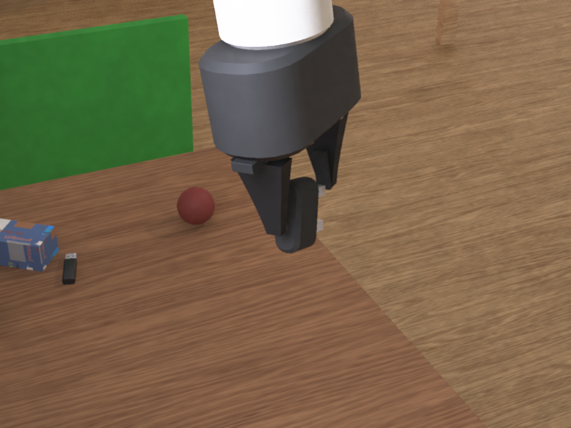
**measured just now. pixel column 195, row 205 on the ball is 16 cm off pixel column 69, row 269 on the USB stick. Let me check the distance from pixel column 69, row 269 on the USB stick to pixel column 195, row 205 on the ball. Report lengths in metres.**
It's 0.16 m.

